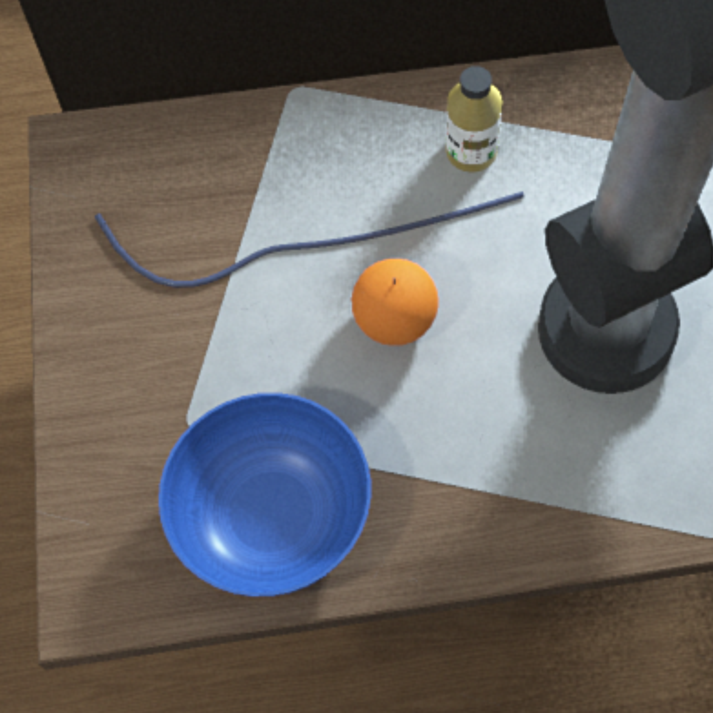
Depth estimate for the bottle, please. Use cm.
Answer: It's 138 cm away.
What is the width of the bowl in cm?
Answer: About 18 cm across.
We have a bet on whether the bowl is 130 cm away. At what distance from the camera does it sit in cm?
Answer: Roughly 129 cm.
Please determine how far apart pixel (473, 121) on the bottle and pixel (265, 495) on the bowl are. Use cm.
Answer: The distance is about 41 cm.
